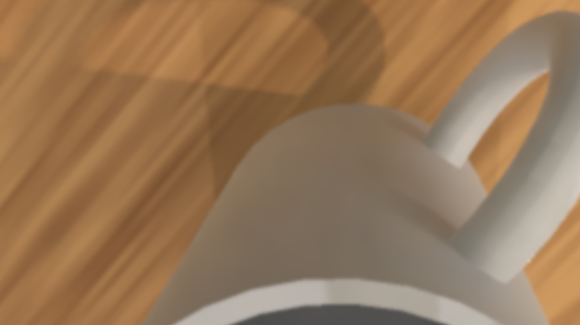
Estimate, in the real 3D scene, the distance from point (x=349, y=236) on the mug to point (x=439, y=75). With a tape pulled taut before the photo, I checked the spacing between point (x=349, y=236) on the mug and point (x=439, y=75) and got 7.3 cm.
7.3 cm.
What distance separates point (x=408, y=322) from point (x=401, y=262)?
8.4 cm.
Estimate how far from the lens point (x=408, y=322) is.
15.5 cm.
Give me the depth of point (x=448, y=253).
8.1 cm.
